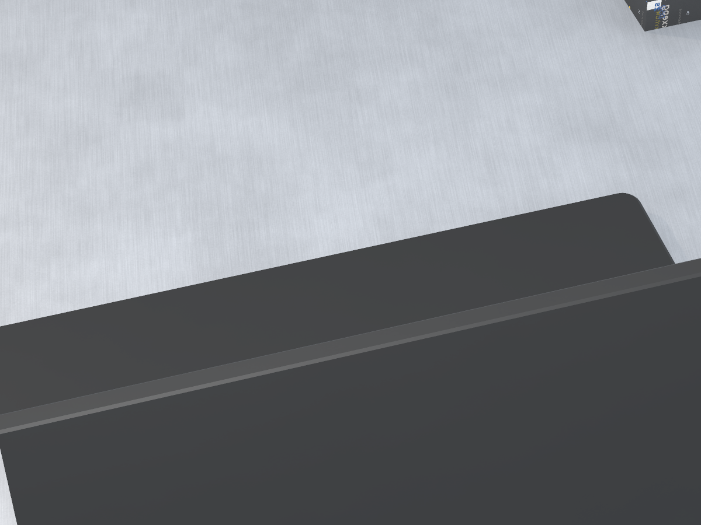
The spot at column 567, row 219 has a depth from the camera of 41.3 in.
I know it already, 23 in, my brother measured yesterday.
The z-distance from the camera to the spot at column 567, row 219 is 23 in.
